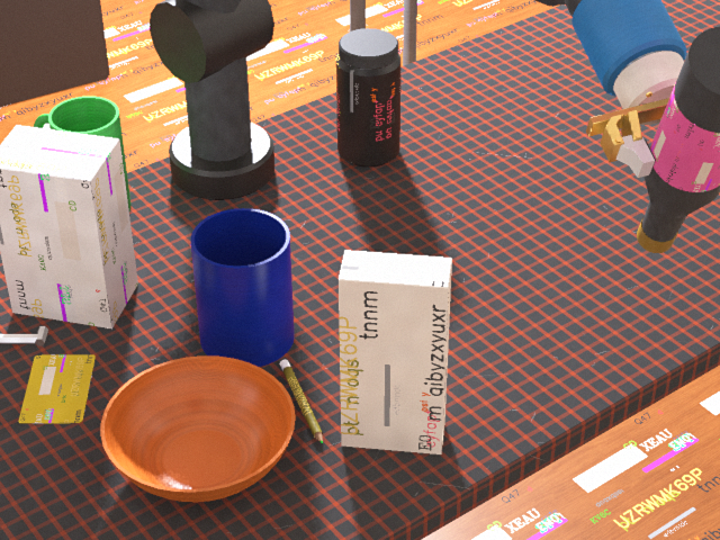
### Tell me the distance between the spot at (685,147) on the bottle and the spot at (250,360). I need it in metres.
about 0.446 m

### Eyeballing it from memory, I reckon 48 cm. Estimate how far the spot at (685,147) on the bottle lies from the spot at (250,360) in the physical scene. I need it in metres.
about 0.446 m

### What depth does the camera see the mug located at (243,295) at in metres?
about 1.217 m

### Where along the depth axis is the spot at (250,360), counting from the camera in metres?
about 1.263 m

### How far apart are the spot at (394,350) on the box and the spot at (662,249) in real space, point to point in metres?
about 0.229 m

